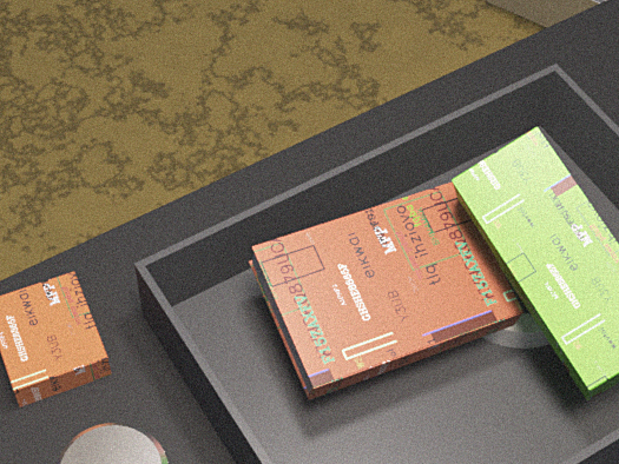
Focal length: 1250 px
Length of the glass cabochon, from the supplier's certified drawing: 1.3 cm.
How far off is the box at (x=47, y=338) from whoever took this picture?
approx. 94.8 cm
